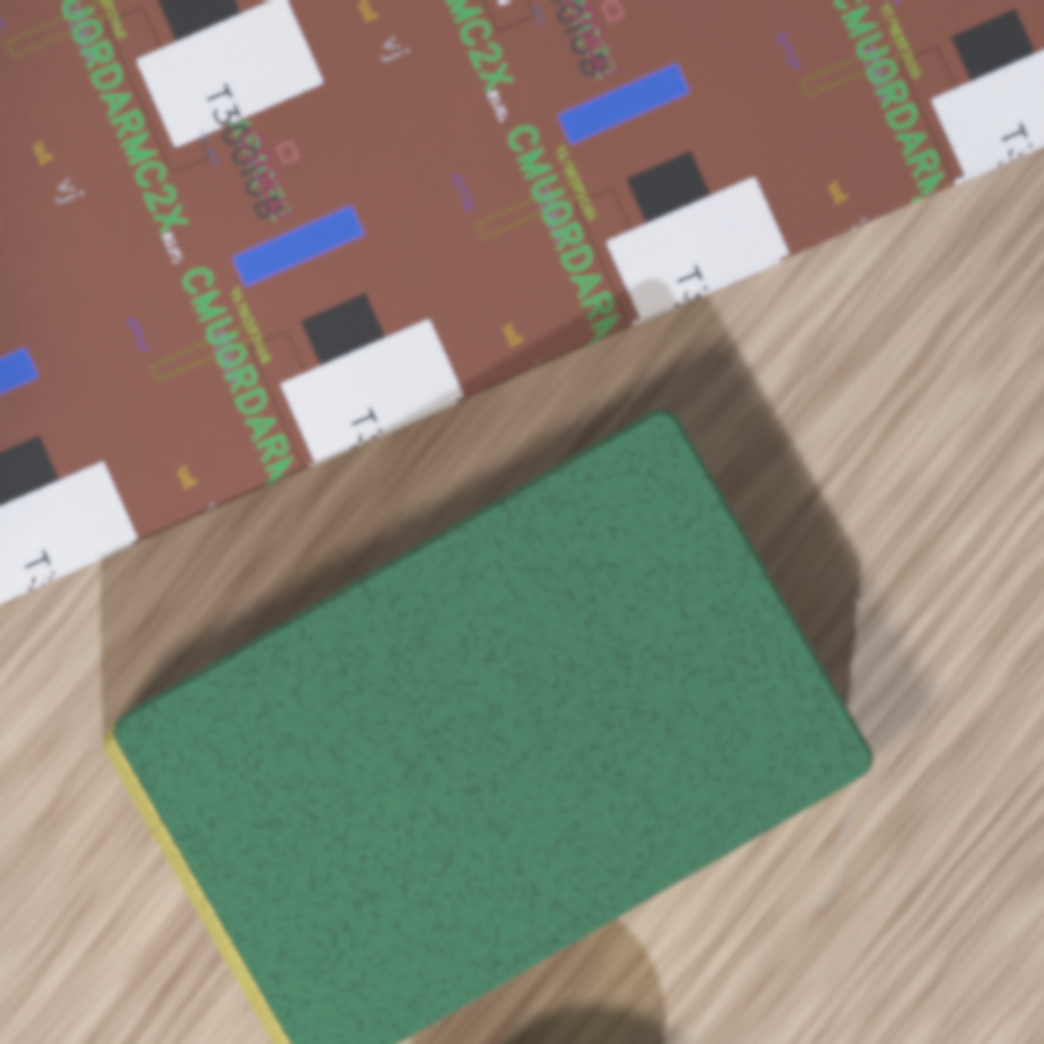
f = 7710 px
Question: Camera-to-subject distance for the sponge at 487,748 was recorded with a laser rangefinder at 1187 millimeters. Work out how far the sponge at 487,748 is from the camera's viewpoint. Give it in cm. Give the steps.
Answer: Depth ≈ 118.7 cm, as given
Answer: 118.7 cm
